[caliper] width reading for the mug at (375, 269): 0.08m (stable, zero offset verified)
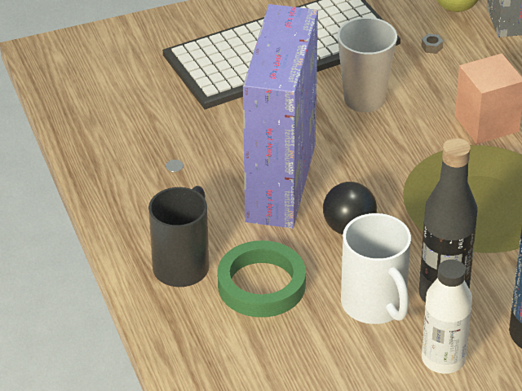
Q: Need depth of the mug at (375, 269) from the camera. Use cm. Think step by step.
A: Real size = 8.0 cm (from the question)
Opposite edges: (341, 267), (407, 269)
Size in the image = √((407 - 341)² + (269 - 267)²) = 66 px
Focal length ≈ 1860 px
Depth = focal length × real size / size in the image = 1860 × 8.0 / 66 = 225.5 cm
